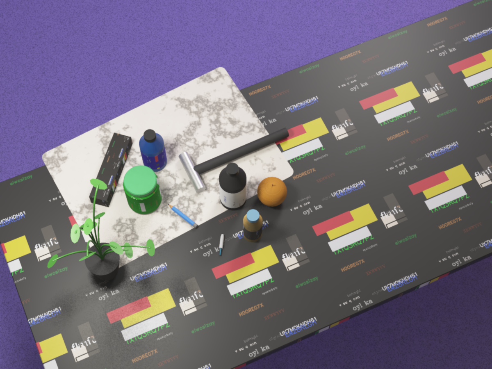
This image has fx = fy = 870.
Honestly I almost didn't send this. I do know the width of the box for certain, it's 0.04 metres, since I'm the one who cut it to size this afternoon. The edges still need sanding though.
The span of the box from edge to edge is 0.04 metres.
